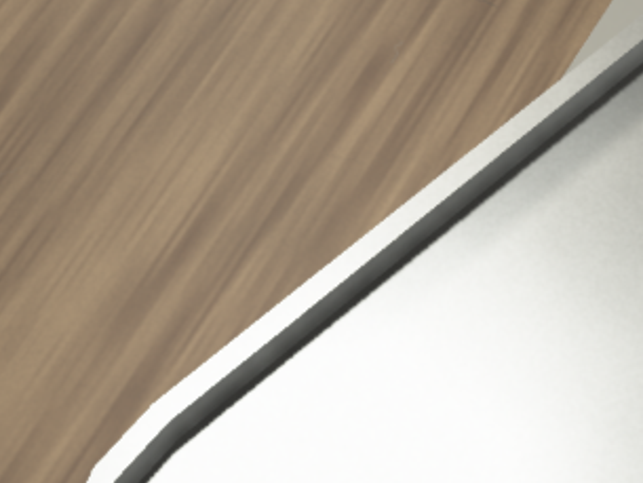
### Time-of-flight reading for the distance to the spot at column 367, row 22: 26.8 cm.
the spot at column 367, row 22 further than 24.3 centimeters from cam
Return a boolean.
True

